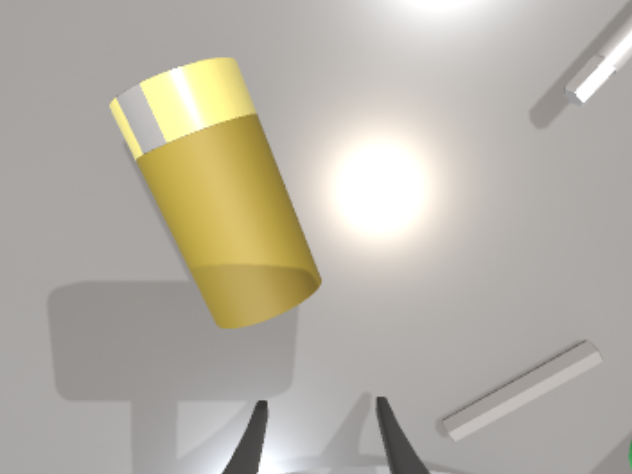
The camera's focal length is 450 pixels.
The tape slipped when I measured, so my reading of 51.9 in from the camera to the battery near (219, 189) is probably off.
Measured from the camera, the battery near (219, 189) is 4.3 in away.
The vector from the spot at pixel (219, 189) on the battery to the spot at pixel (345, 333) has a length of 2.7 in.
